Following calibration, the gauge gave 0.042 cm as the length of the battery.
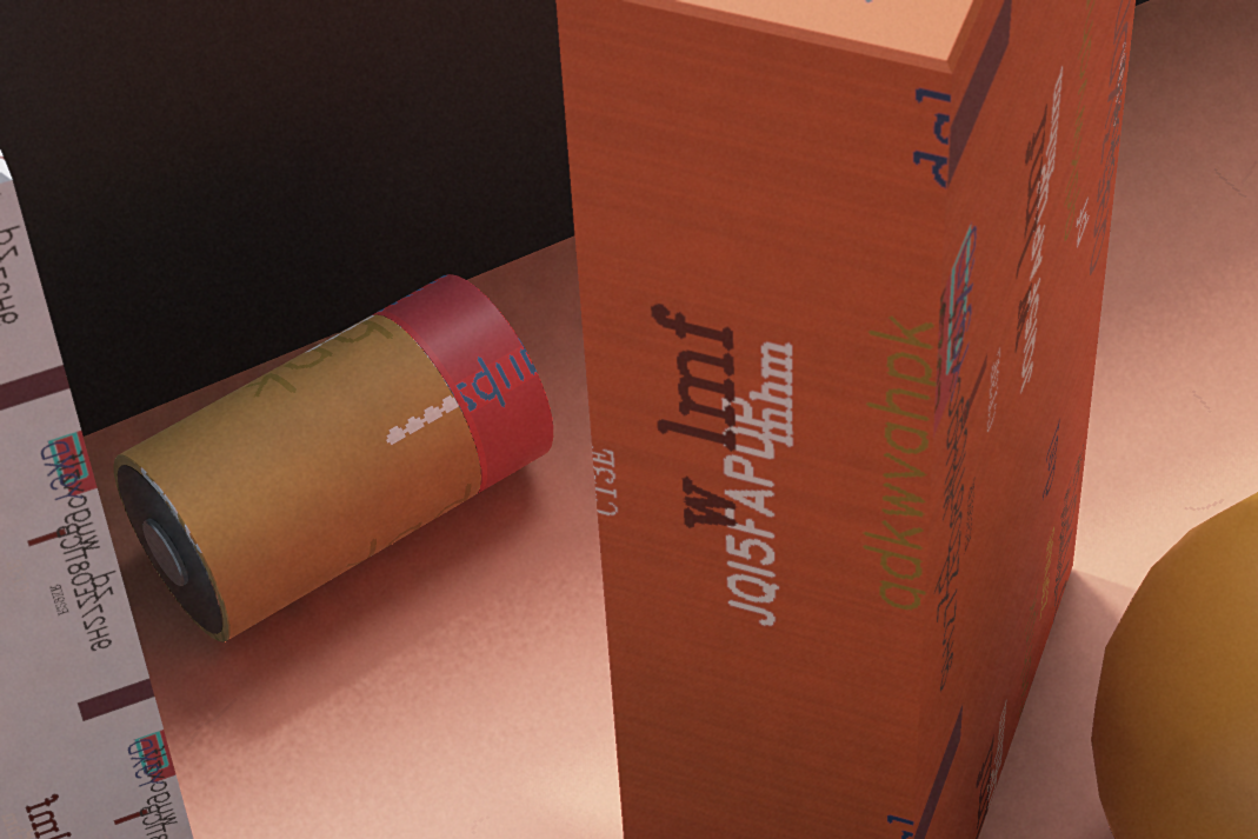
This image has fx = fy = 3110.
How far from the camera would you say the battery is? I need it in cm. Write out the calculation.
0.042 cm can't be right, so I'll go by the picture.
Physical size ≈ 6.6 cm
Edges: (151, 559), (523, 347)
Size in the image = √((523 - 151)² + (559 - 347)²) = 428 px
Depth = focal length × physical size / size in the image = 3110 × 6.6 / 428 = 48.0 cm
